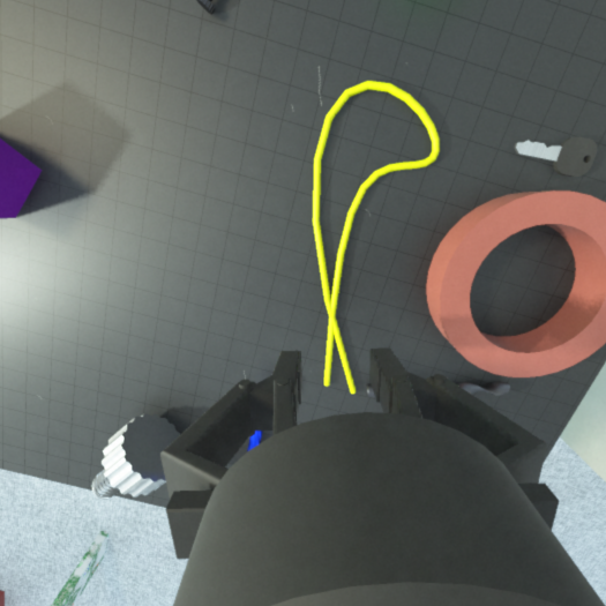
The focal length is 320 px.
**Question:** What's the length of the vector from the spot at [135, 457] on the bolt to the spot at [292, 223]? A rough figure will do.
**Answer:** About 0.18 metres.

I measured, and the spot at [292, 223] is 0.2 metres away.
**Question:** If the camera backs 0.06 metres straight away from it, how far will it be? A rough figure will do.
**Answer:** 0.26 metres.

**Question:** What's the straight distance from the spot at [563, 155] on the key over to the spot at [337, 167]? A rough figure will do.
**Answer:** About 0.13 metres.

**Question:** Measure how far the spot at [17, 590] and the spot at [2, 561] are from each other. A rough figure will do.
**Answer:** About 0.21 metres.

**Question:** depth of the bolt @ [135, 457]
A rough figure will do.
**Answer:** About 0.21 metres.

